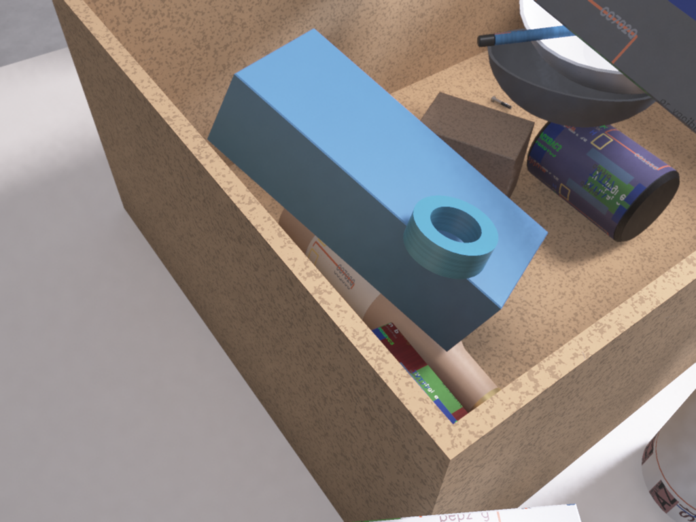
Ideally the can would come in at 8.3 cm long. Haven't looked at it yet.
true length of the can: 12.4 cm
